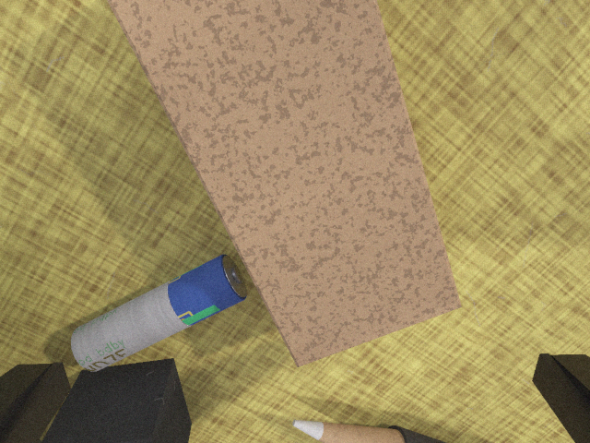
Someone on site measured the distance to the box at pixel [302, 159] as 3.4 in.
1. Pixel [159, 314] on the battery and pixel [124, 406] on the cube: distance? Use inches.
About 1.2 in.
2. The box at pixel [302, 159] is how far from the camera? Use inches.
3.4 in.
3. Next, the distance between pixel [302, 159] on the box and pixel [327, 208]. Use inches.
About 0.5 in.
